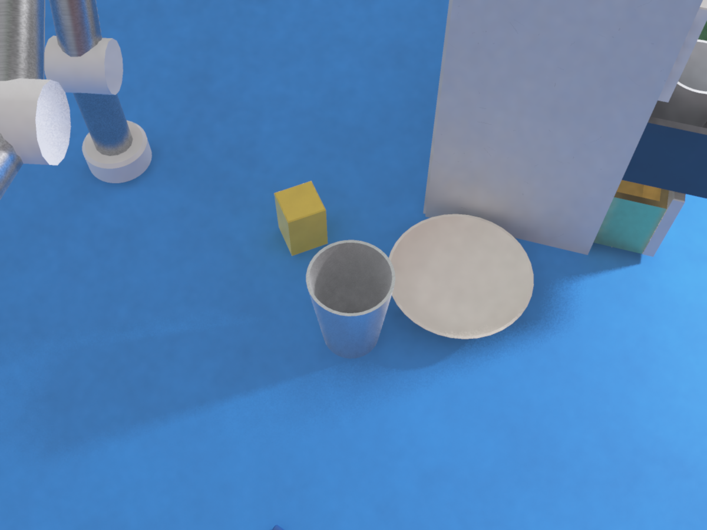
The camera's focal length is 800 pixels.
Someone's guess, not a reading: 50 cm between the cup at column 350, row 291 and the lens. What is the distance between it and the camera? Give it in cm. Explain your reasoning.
Actual span ≈ 7.9 cm
Opposite edges: (314, 310), (394, 284)
Span in pixels = √((394 − 314)² + (310 − 284)²) = 84 px
Depth = focal length × actual span ÷ span in pixels = 800 × 7.9 ÷ 84 = 75.2 cm
